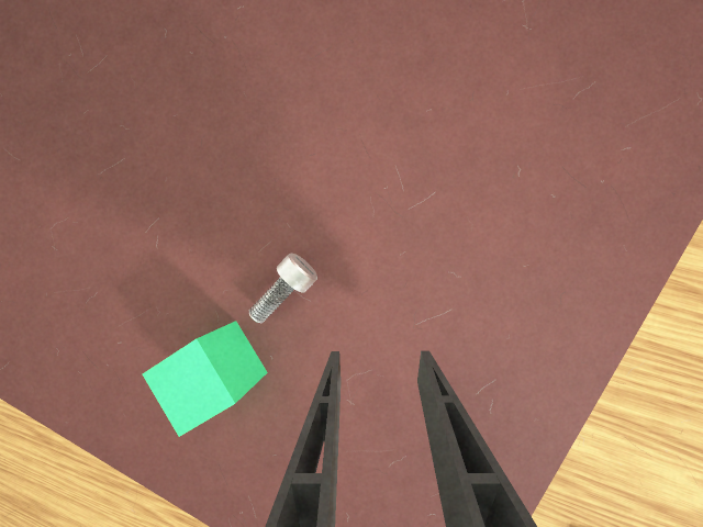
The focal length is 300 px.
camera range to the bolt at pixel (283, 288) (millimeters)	150
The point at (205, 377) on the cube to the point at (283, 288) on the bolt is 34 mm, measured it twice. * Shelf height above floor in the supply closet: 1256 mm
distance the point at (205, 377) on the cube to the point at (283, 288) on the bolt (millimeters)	34
